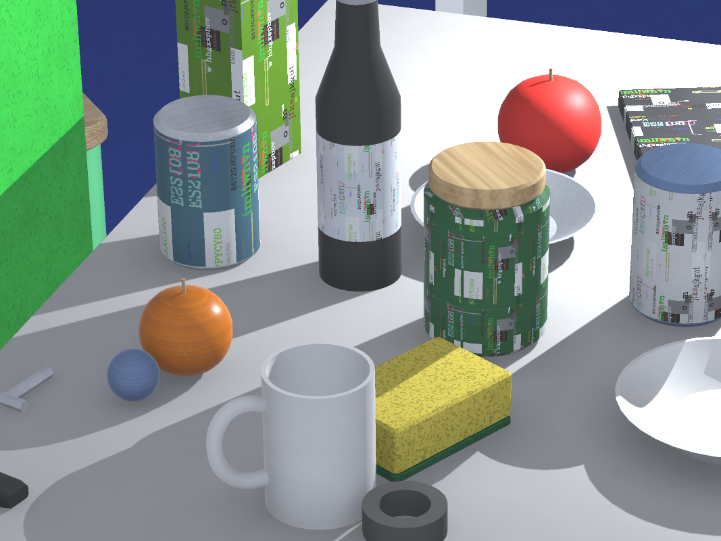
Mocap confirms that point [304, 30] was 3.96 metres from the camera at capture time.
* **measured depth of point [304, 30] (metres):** 3.96
